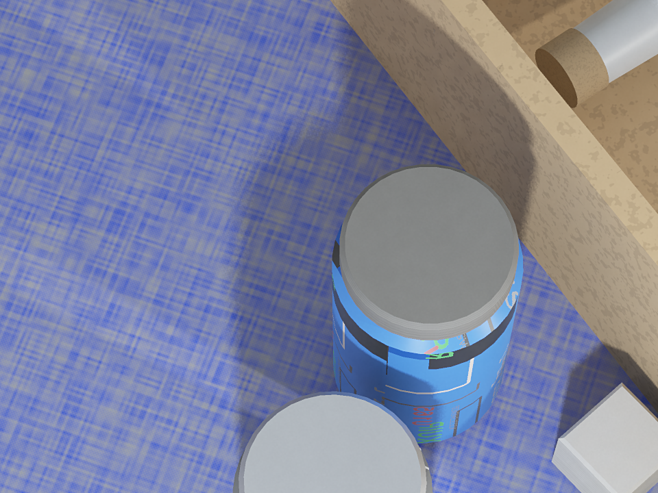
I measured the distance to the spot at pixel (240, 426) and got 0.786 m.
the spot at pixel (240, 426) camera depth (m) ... 0.786
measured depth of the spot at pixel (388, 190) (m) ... 0.694
